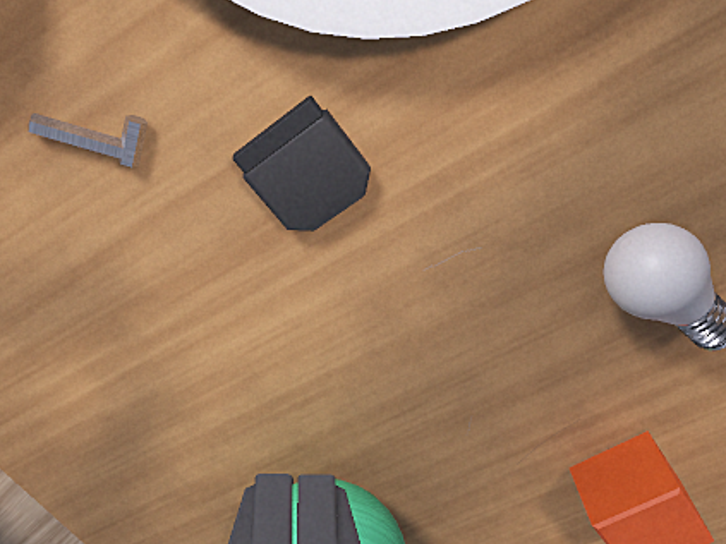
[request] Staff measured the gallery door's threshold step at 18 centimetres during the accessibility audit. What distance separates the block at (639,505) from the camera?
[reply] Maybe 29.6 centimetres.
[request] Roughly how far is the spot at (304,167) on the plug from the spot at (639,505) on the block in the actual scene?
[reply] About 17.8 centimetres, straight-line.
